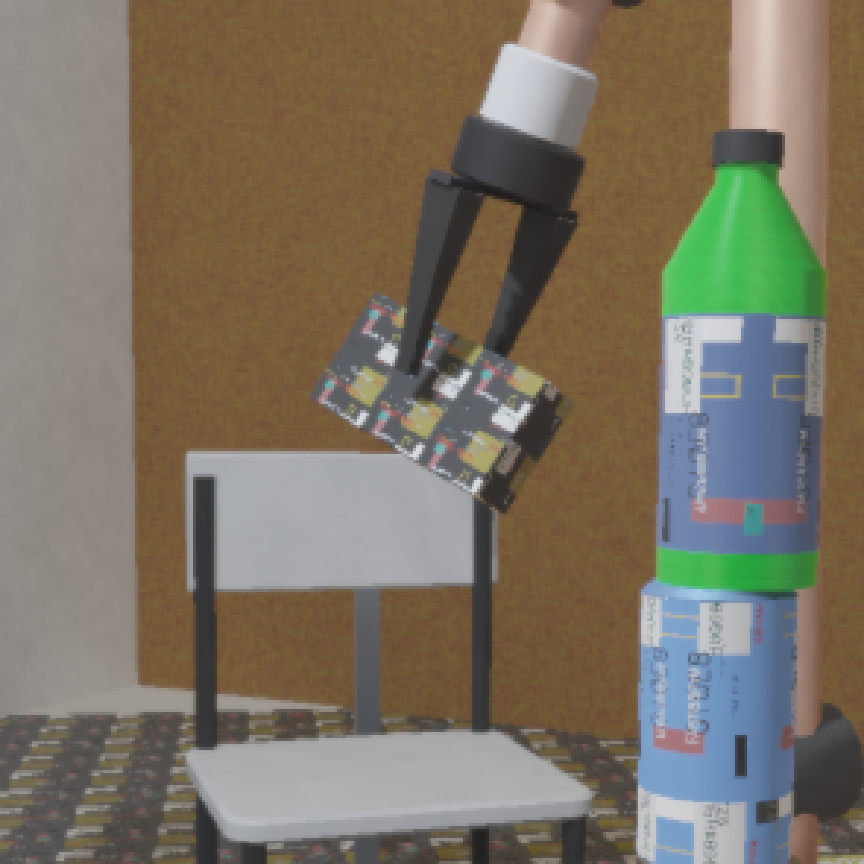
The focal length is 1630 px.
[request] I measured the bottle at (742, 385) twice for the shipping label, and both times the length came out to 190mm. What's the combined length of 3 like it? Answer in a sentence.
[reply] It works out to 570mm.
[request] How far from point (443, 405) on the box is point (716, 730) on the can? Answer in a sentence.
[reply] It comes to 461mm.
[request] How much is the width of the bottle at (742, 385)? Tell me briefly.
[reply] 67mm
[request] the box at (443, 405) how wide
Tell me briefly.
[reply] 85mm
